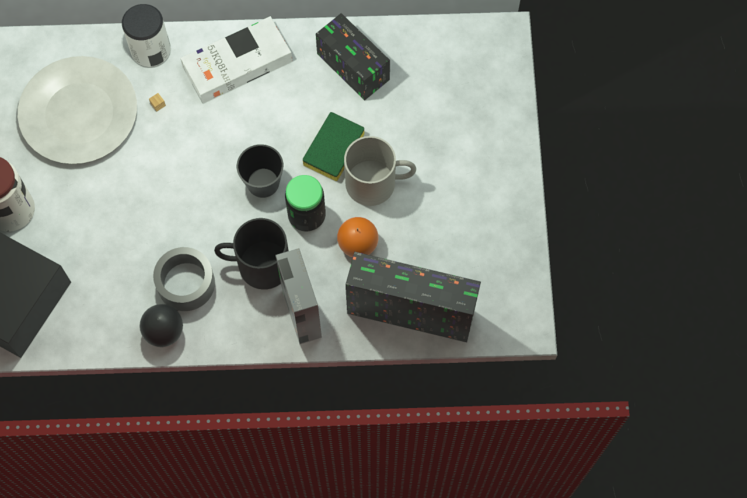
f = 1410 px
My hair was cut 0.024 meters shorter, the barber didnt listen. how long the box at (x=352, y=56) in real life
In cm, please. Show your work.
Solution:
Depth ≈ 255.1 cm
Endpoints: (323, 27), (382, 85)
Apparent size = √((382 − 323)² + (85 − 27)²) = 83 px
True size = depth × apparent size / focal length = 255.1 × 83 / 1410 = 15.0 cm
